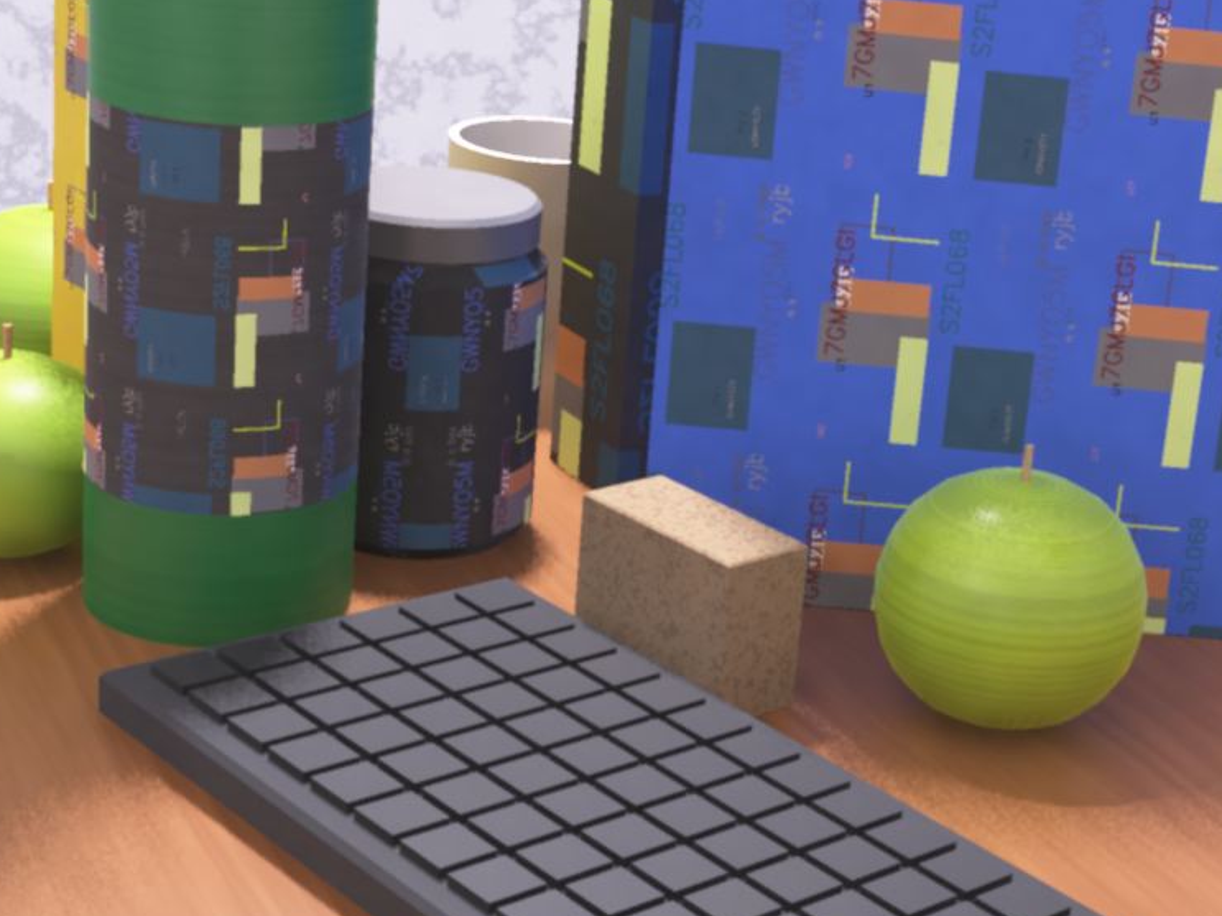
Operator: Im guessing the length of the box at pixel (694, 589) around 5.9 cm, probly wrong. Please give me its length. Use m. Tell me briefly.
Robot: Around 0.07 m, longest side.
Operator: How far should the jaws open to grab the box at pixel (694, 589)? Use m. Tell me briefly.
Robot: About 0.047 m across.
